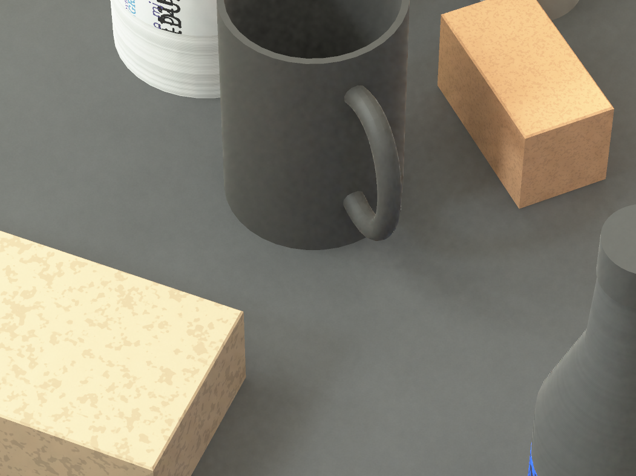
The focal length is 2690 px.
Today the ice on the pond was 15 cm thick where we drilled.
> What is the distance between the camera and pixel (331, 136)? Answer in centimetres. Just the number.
109.9
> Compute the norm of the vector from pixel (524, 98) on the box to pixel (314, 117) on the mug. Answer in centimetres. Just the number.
10.7
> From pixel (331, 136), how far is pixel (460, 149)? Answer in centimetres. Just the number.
10.8
